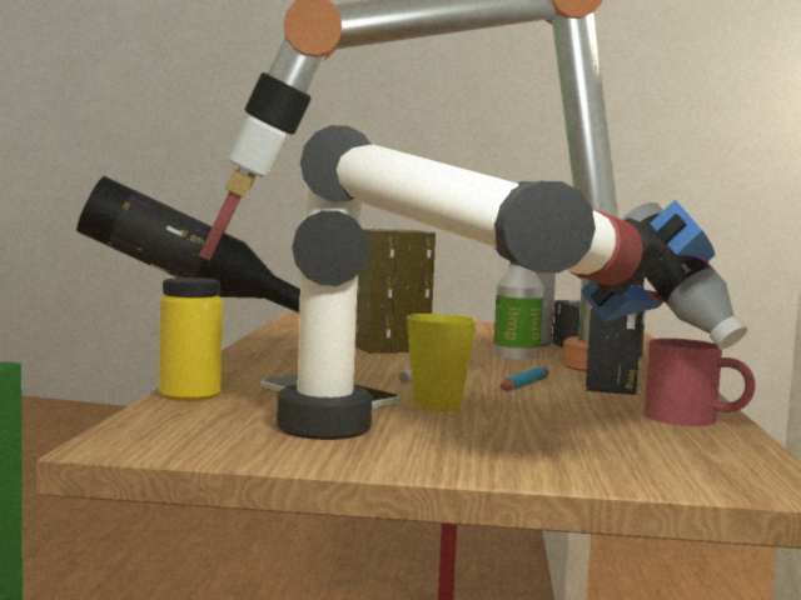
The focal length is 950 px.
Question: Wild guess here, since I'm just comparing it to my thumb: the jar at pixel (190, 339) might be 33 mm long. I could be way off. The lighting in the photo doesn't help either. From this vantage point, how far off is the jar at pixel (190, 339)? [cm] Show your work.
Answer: Real size ≈ 12.3 cm
Endpoints: (190, 278), (190, 400)
Size in the image = 400 - 278 = 122 px
Distance from the camera = focal length × real size / size in the image = 950 × 12.3 / 122 = 95.8 cm
